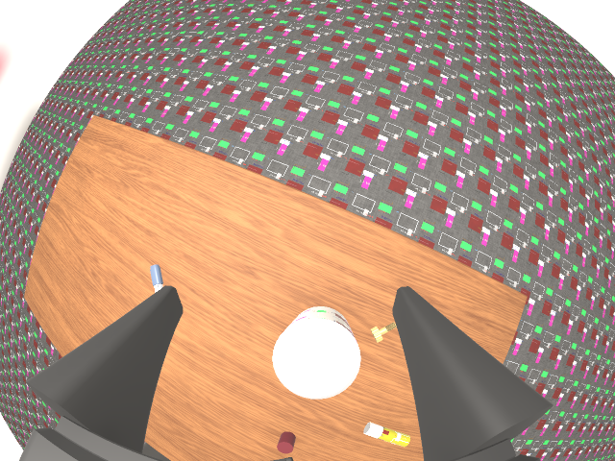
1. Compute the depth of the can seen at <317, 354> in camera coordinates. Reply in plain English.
Depth: 19.3 centimetres.
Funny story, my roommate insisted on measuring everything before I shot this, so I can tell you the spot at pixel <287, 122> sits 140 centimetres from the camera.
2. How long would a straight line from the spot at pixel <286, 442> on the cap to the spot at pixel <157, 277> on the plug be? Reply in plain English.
Straight line: 28.4 centimetres.
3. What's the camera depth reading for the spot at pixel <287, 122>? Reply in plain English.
It's 140 centimetres away.
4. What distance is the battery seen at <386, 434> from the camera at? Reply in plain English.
Depth: 24.9 centimetres.
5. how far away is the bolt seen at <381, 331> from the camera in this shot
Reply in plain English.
28.3 centimetres.
